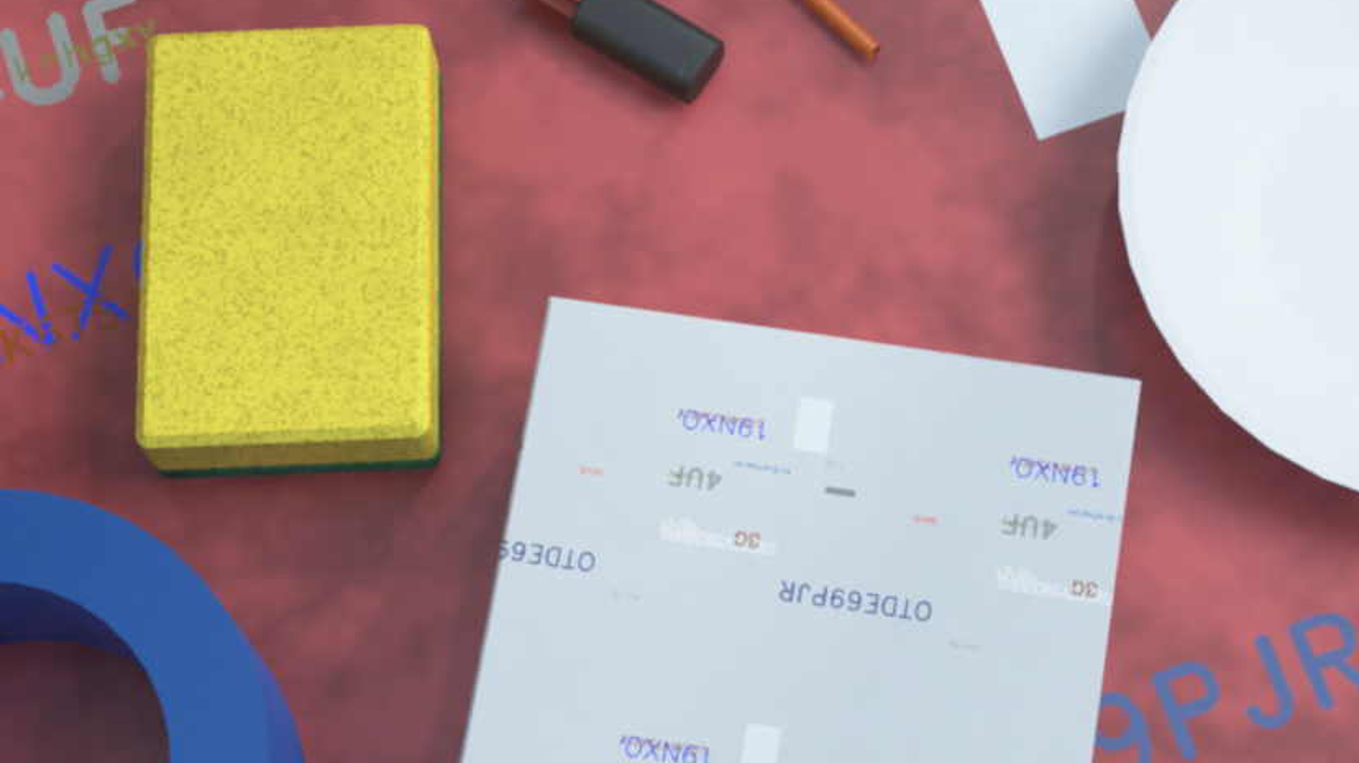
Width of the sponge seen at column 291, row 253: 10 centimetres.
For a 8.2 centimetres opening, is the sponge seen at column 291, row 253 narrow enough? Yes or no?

no

